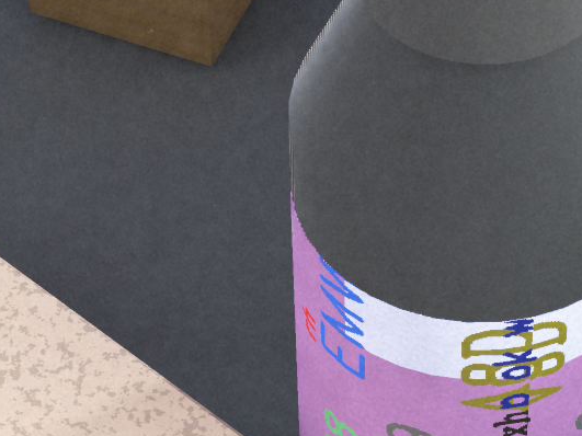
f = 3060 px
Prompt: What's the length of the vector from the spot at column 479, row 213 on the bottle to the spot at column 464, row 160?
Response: 0.7 cm

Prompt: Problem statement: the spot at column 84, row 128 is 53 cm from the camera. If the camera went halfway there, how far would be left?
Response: 26.5 cm

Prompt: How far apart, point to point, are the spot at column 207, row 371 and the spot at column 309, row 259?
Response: 8.7 cm

